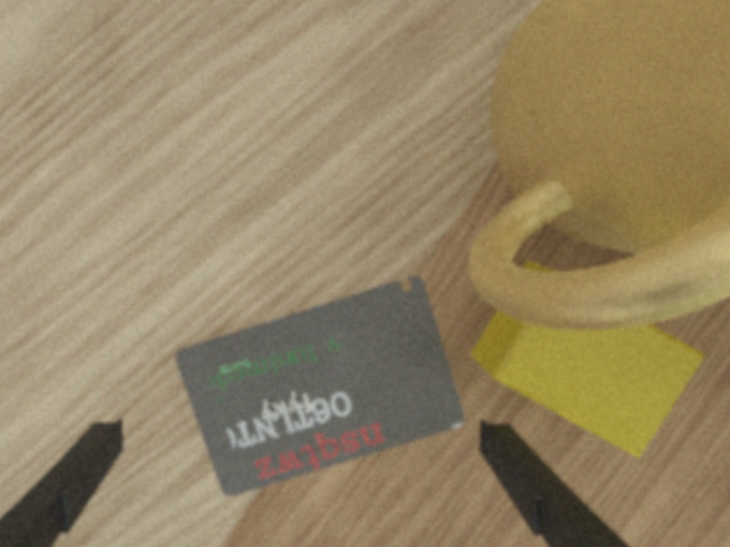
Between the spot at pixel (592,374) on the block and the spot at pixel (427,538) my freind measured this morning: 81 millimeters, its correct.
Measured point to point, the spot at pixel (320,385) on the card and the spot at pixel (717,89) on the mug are 126 millimeters apart.
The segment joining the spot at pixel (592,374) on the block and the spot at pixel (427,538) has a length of 81 millimeters.
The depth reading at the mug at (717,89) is 73 millimeters.
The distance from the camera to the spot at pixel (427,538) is 176 millimeters.
